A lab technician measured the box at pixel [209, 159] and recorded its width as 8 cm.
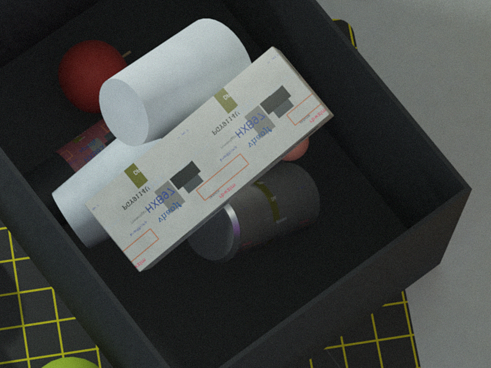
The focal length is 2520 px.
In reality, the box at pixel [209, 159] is 8 cm wide.
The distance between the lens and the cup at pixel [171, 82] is 220 cm.
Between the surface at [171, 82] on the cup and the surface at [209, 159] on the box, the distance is 8 cm.
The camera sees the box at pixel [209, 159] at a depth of 218 cm.
